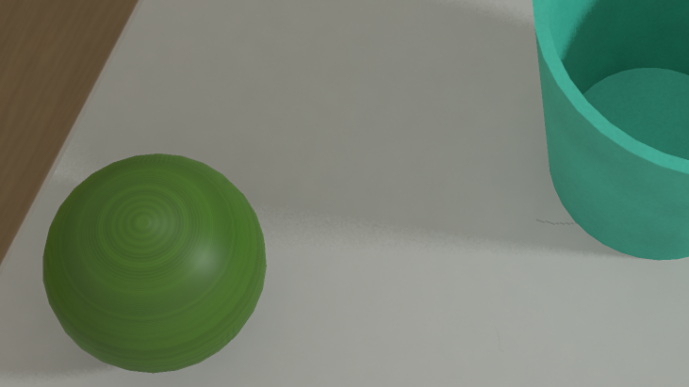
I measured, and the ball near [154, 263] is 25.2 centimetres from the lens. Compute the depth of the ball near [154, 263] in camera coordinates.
The camera is 25.2 centimetres from the ball near [154, 263].

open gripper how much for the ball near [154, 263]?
3.6 centimetres

